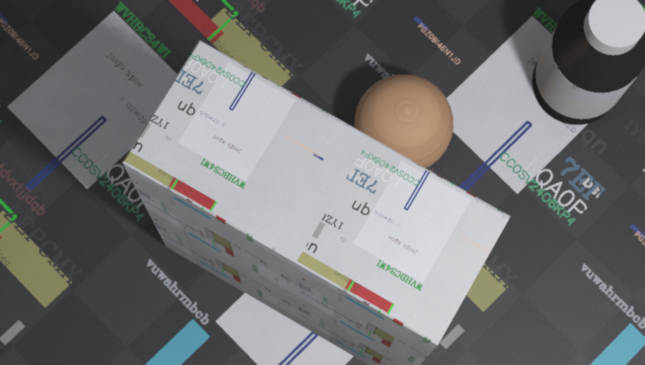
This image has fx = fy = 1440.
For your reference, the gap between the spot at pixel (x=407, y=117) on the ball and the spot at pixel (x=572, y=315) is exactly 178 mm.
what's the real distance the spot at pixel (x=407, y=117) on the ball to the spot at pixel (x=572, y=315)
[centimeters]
17.8cm
